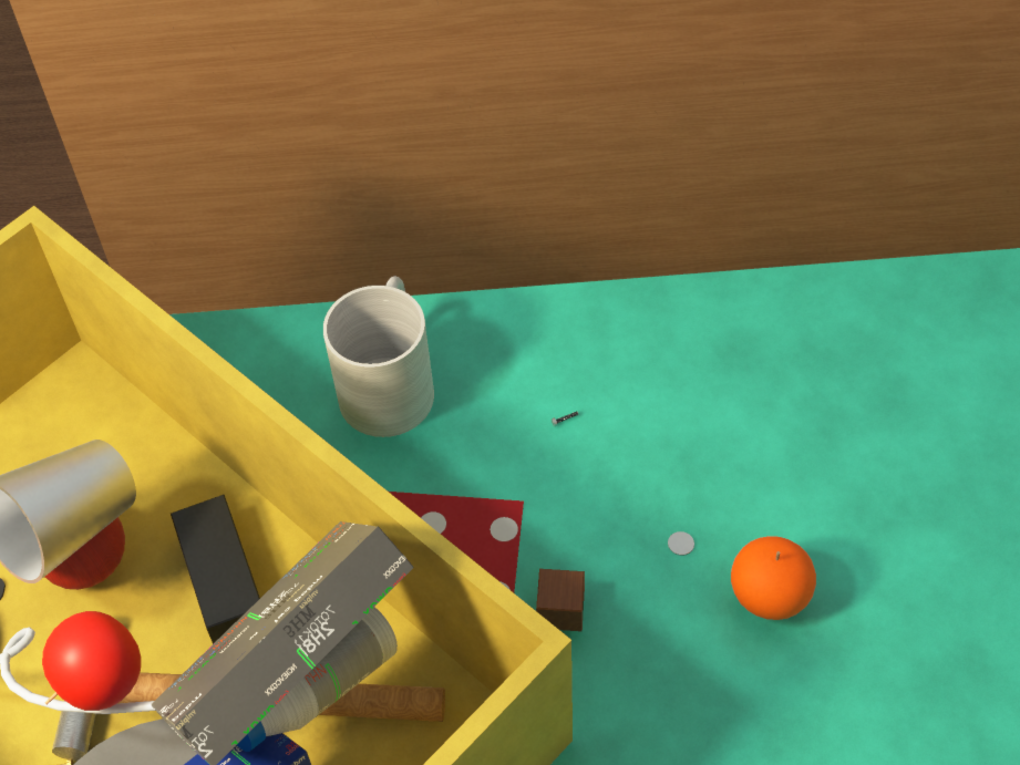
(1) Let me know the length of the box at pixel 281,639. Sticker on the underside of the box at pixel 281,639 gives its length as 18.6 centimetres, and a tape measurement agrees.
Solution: 18.6 centimetres.
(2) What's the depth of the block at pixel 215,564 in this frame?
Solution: 125.1 centimetres.
